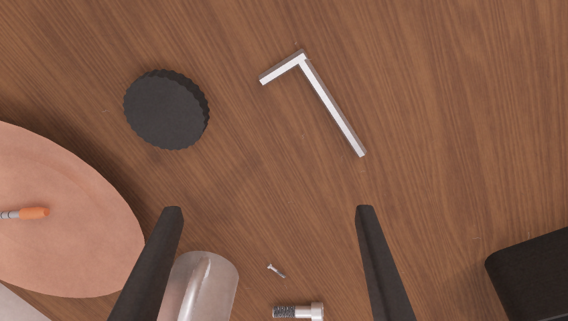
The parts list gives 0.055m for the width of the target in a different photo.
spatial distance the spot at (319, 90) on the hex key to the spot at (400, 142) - 0.071m
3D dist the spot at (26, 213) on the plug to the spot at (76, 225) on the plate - 0.04m
